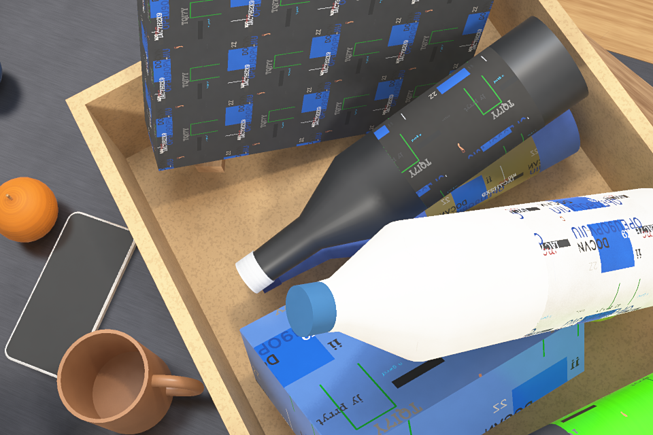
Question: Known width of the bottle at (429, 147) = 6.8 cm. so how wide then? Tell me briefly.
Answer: 6.8 cm, going by the figure you gave.

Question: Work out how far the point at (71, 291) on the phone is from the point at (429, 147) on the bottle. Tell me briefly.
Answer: It comes to 33.8 cm.

